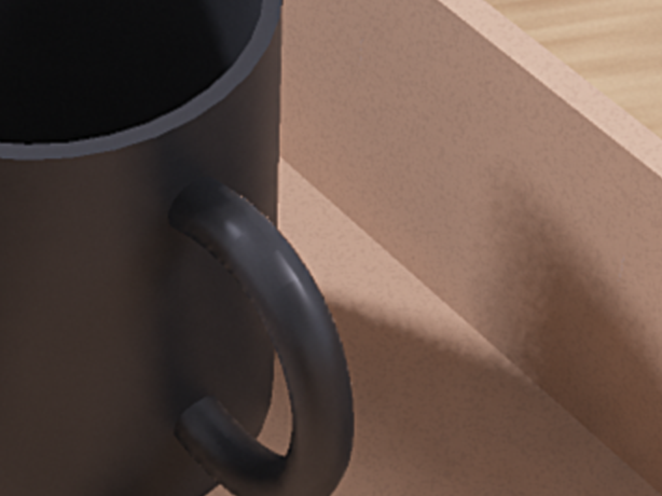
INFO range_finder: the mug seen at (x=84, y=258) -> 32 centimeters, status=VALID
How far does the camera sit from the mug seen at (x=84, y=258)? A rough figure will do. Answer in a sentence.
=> Seen from the camera, the mug seen at (x=84, y=258) lies at a depth of 32 centimeters.
